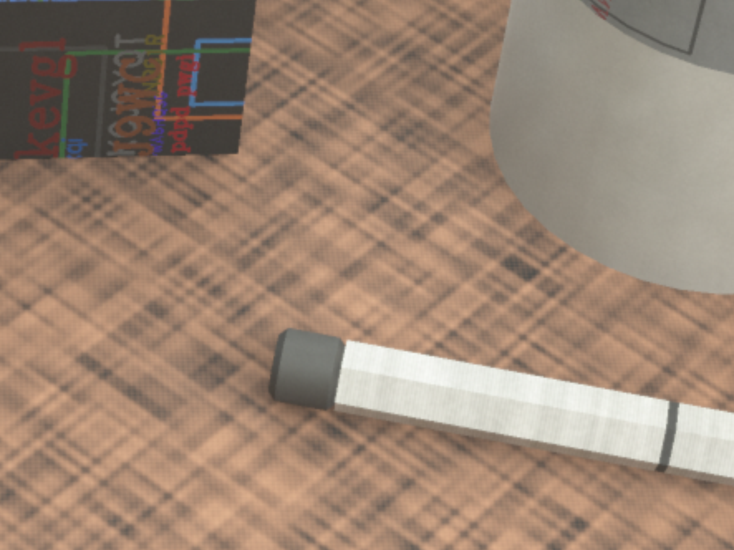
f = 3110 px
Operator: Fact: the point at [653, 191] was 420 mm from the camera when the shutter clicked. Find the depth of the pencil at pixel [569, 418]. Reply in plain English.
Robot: The z-distance from the camera to the pencil at pixel [569, 418] is 400 mm.
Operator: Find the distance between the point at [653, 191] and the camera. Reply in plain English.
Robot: In camera coordinates, the point at [653, 191] has a depth of 420 mm.
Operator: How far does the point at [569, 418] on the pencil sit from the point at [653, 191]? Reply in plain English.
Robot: Going straight from the point at [569, 418] on the pencil to the point at [653, 191] covers 38 mm.
